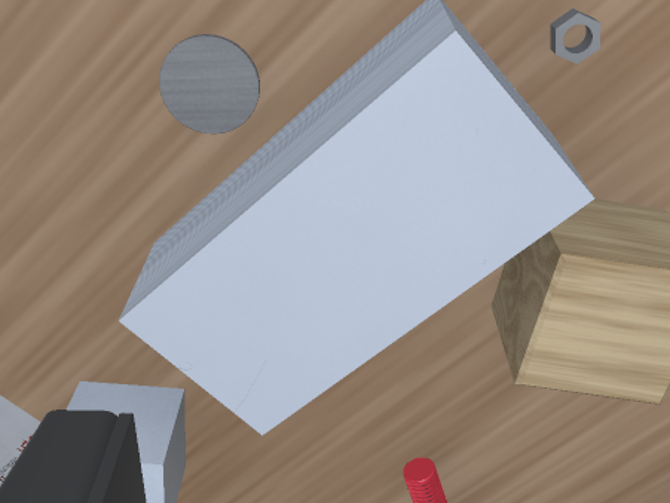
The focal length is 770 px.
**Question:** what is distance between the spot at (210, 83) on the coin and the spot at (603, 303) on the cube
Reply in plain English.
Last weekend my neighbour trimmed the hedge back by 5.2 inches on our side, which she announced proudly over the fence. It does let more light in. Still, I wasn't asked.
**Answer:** Straight line: 3.9 inches.

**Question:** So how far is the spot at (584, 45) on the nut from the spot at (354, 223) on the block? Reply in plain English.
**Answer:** Roughly 2.6 inches in a straight line.

